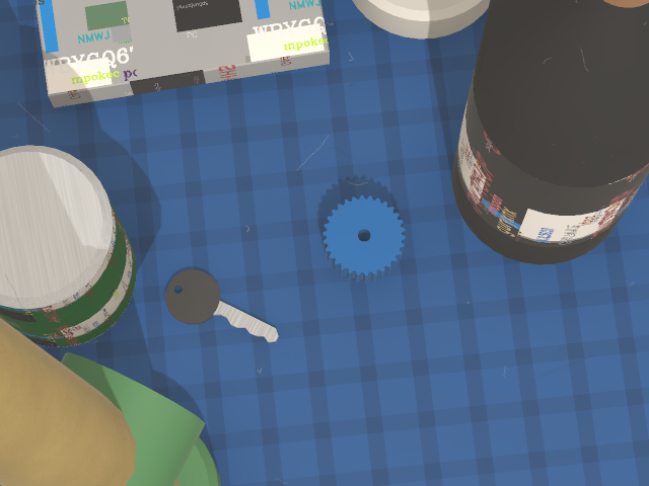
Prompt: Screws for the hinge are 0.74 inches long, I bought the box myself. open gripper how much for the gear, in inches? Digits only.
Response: 1.6

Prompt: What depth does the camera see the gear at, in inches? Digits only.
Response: 37

